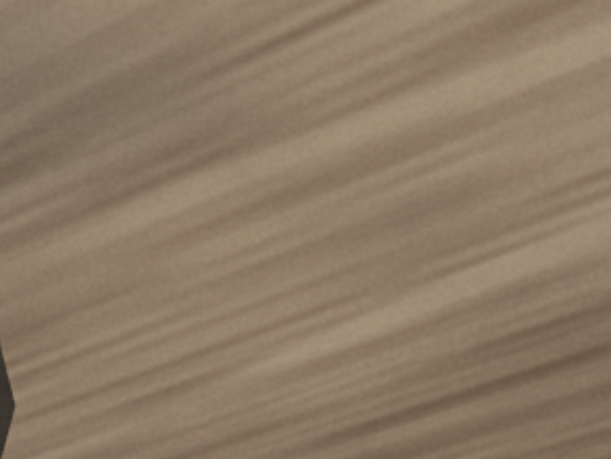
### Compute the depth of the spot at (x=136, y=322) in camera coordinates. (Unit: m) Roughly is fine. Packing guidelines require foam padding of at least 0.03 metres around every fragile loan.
Roughly 0.22 metres.

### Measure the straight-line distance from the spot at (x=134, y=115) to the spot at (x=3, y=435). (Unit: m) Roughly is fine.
Roughly 0.06 metres.

